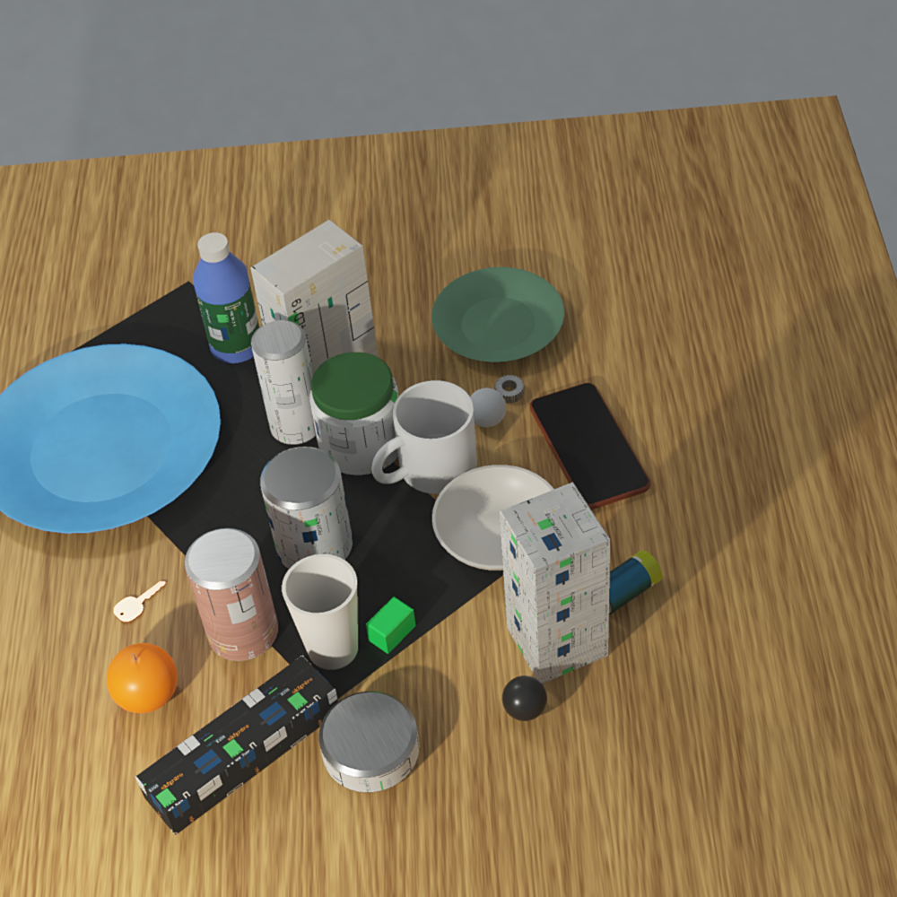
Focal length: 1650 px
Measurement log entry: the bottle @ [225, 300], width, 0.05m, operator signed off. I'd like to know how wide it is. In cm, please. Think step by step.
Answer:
True span = 5.0 cm (your figure)
No estimate is needed, so the answer is 5.0 cm.
